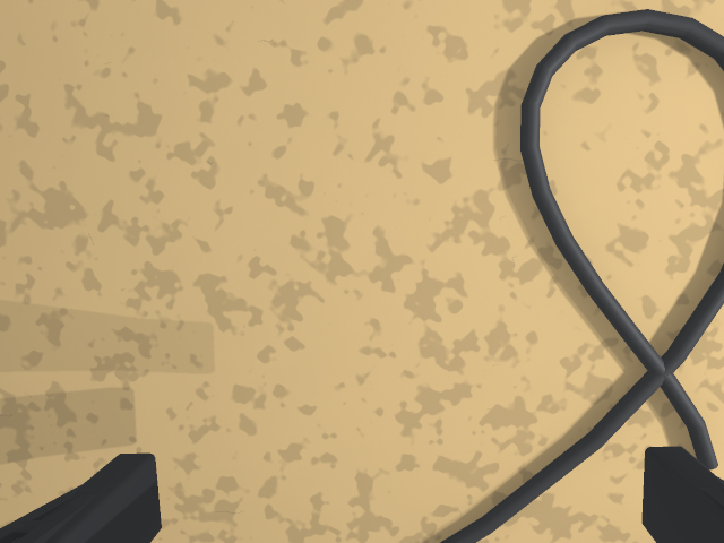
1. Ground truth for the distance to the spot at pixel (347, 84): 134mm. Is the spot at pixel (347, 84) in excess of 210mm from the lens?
No.
